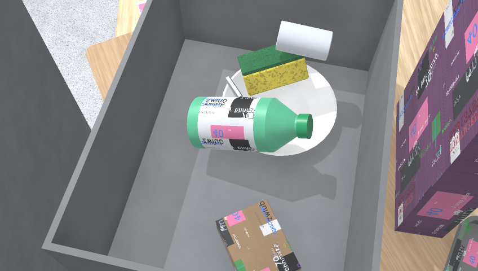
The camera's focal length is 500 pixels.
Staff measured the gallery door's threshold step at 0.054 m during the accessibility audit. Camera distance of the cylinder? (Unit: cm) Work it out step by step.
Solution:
True span ~ 3.6 cm
Opposite edges: (301, 54), (307, 26)
Apparent span = sqrt((307 - 301)**2 + (54 - 26)**2) = 29 px
Distance = focal length * true span / apparent span = 500 * 3.6 / 29 = 62.1 cm
